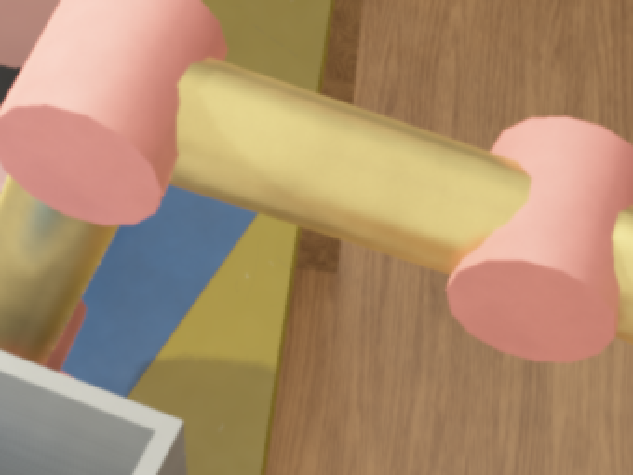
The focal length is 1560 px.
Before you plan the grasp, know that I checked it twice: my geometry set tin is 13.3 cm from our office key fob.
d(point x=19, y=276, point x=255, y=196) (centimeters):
14.3
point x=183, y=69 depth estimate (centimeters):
59.4
